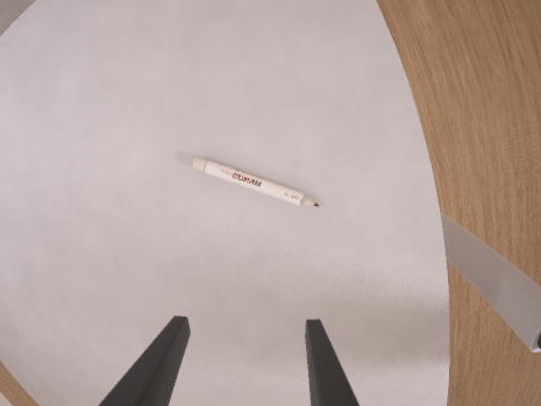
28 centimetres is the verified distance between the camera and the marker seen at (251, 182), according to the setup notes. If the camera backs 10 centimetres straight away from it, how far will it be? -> 38 centimetres
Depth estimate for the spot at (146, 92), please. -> 27 centimetres
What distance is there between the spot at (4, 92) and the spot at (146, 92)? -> 24.3 centimetres
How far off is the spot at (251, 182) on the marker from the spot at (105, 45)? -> 22.4 centimetres
